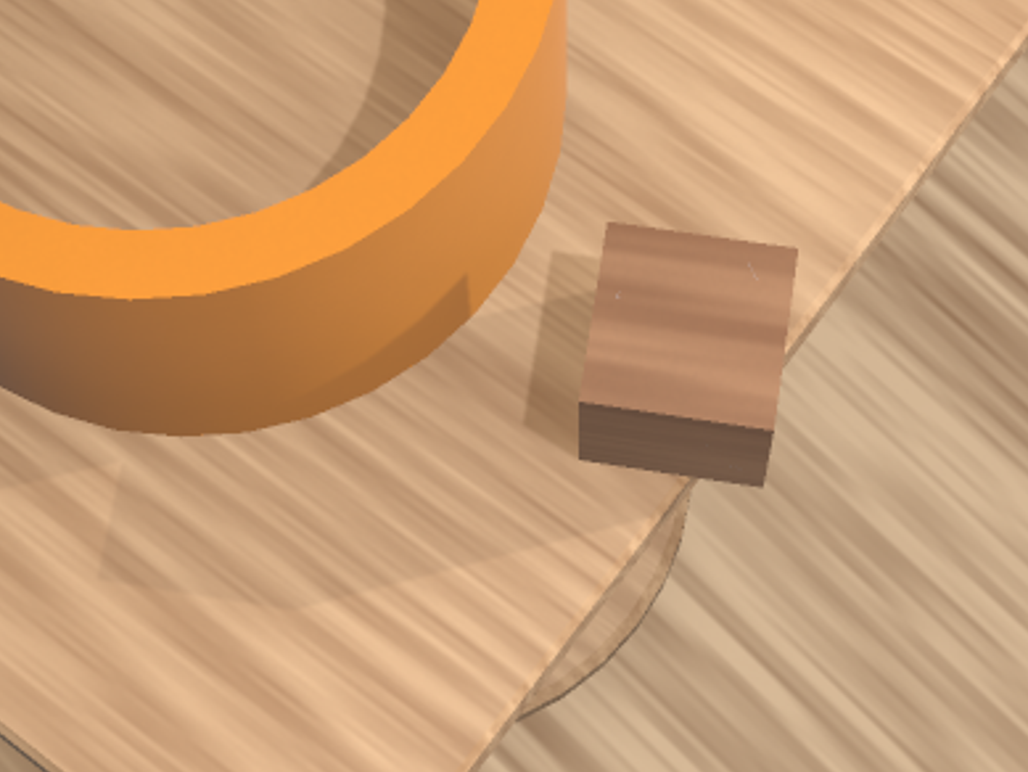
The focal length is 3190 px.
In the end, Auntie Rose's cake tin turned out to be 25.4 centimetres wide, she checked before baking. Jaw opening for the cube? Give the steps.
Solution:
Distance ≈ 36.2 cm
Edge pixels: (590, 339), (781, 368)
Size in pixels = sqrt((781 - 590)^2 + (368 - 339)^2) = 193 px
Real size = distance * size in pixels / focal length = 36.2 * 193 / 3190 = 2.2 cm
